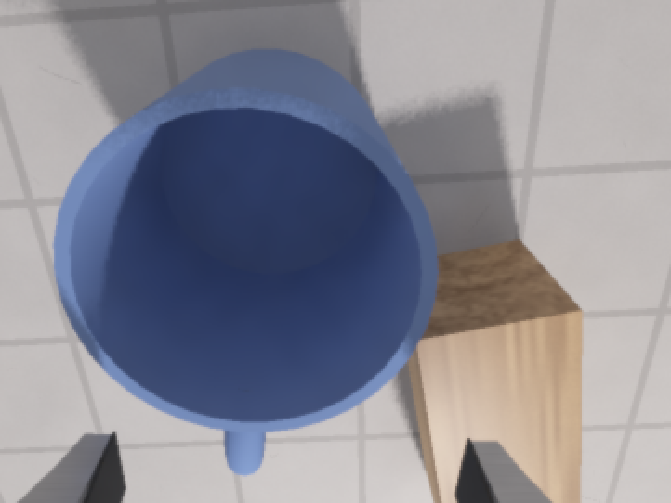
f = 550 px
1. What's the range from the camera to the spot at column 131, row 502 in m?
0.228
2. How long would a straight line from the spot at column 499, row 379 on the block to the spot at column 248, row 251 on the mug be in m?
0.085
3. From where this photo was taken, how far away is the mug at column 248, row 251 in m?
0.179
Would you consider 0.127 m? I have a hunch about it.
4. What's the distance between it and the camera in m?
0.179
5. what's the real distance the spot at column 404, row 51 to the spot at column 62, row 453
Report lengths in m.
0.198
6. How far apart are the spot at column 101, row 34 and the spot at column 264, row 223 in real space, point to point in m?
0.07
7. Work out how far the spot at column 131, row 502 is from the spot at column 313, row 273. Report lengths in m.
0.14
